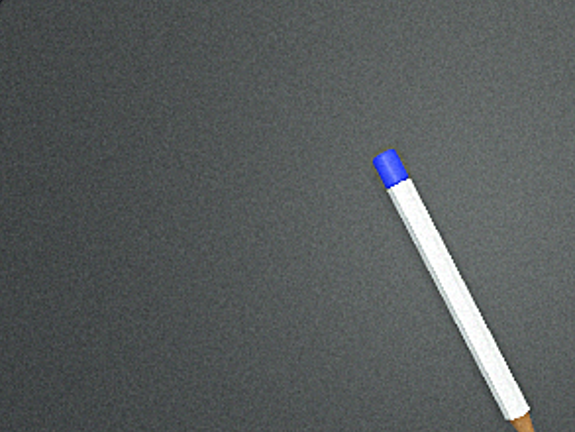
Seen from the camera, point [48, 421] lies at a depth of 15.8in.
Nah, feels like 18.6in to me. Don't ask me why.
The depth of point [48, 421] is 15.8in.
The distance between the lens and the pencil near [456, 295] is 13.5in.
